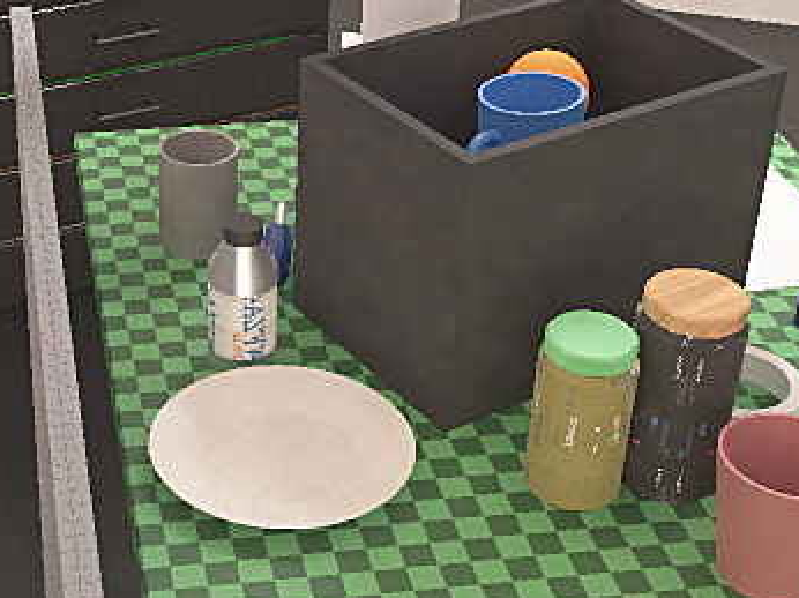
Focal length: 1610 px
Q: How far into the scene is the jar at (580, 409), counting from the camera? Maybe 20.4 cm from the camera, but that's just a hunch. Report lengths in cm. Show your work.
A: True size ≈ 6.3 cm
Edges: (531, 404), (630, 418)
Size in the image = √((630 − 531)² + (418 − 404)²) = 100 px
Depth = focal length × true size / size in the image = 1610 × 6.3 / 100 = 101.4 cm
